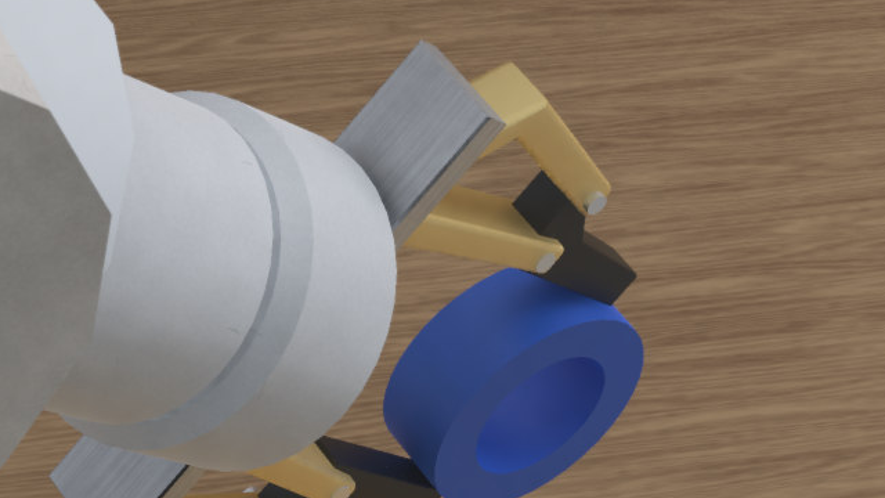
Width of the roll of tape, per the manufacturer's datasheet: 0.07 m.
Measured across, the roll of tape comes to 0.07 m.
